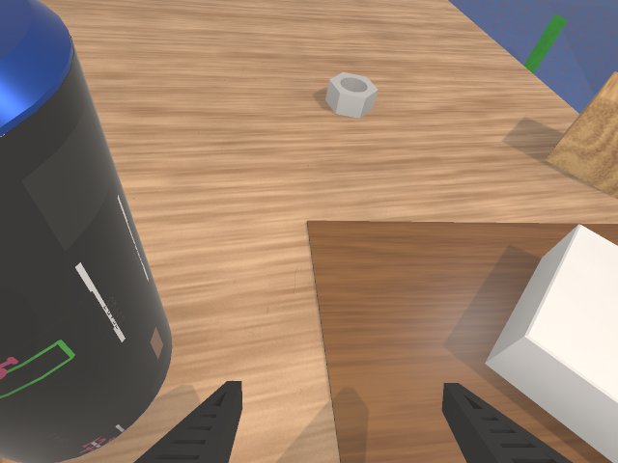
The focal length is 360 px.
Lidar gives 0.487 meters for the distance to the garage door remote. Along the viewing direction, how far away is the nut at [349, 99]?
Around 0.262 meters.
